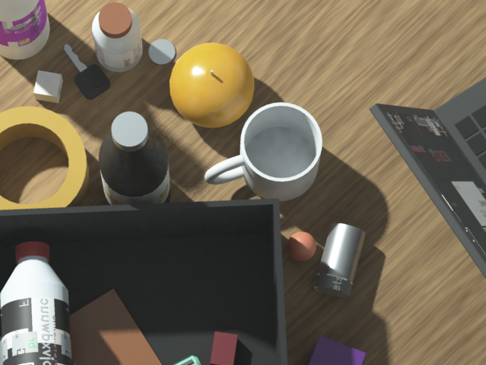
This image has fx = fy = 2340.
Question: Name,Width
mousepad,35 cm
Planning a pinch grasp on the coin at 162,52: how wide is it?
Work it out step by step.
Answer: Depth: about 218.9 cm
Opposite edges: (148, 51), (175, 51)
Size in pixels = 175 - 148 = 27 px
True size = depth * size in pixels / focal length = 218.9 * 27 / 2340 = 2.5 cm
